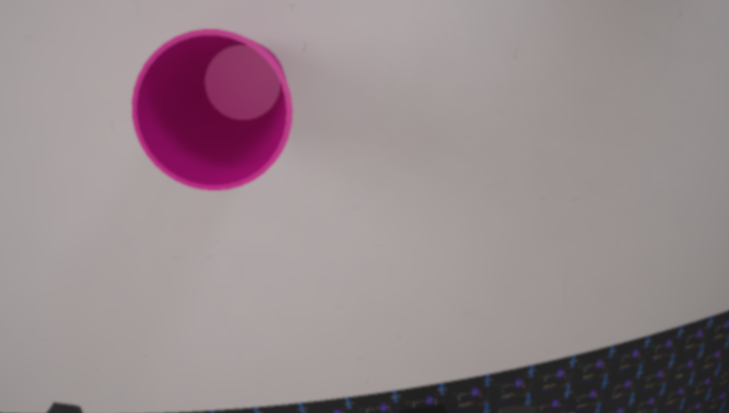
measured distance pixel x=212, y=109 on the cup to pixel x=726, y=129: 45 cm
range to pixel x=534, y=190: 38 cm
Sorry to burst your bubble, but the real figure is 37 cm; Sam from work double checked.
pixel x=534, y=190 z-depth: 37 cm
